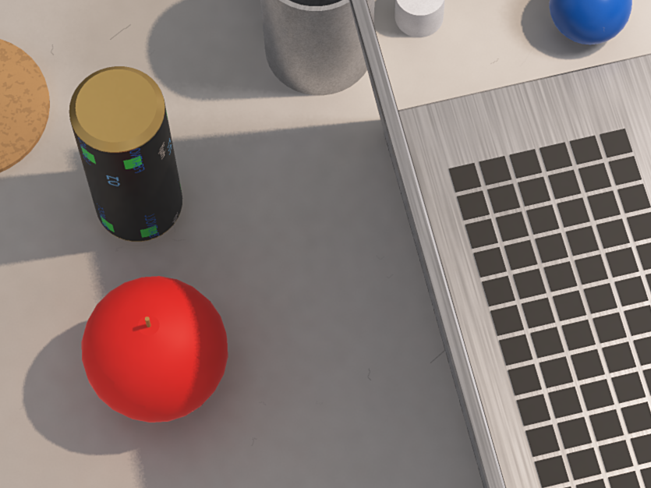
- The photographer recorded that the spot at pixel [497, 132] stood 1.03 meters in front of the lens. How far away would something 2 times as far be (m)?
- That would be 2.06 meters.
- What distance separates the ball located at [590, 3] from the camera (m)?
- The ball located at [590, 3] is at a depth of 1.02 meters.
